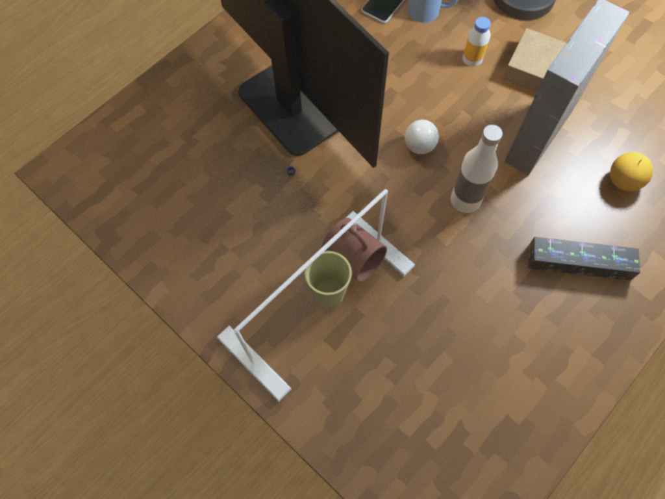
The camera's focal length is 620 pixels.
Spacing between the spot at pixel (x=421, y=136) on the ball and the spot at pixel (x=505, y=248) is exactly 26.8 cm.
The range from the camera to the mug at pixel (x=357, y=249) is 104.1 cm.
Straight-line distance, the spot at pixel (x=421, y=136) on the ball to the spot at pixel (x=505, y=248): 26.8 cm.
